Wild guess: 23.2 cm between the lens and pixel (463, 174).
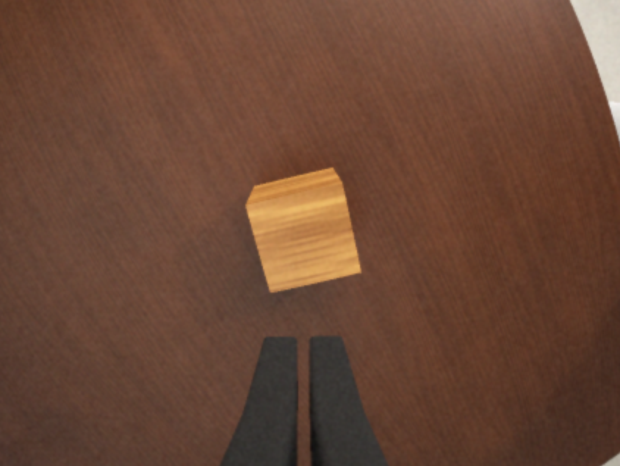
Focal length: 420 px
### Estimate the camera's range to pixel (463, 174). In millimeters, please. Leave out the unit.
227

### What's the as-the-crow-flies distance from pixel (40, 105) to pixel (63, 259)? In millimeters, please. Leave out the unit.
97

